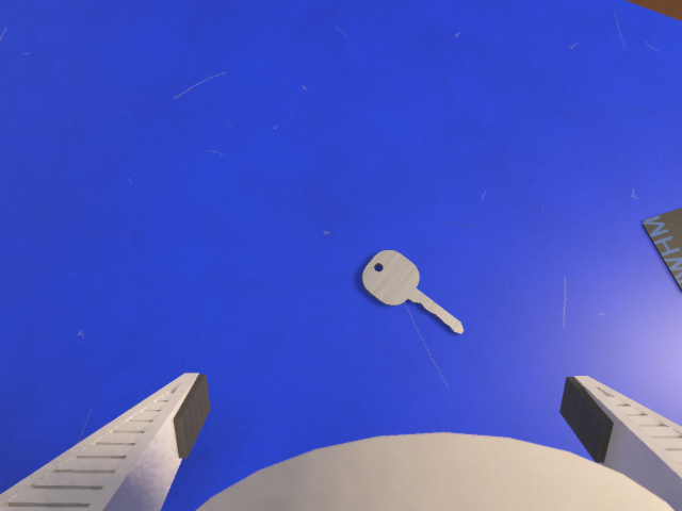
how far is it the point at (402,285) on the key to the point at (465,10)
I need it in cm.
16.9 cm
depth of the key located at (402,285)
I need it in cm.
18.4 cm
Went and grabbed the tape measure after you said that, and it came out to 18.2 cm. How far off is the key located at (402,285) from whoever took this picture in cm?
18.2 cm
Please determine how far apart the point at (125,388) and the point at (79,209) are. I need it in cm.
8.3 cm
